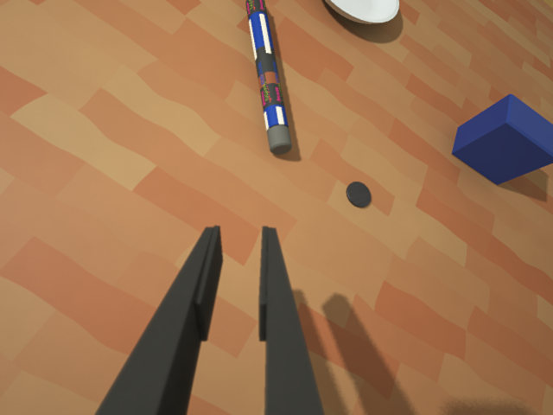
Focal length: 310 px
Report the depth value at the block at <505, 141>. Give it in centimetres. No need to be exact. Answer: 22 centimeters.
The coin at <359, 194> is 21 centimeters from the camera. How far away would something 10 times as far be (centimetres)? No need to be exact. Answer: 210 centimeters.
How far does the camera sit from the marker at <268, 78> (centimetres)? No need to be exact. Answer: 20 centimeters.
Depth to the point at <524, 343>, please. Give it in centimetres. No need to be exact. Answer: 22 centimeters.
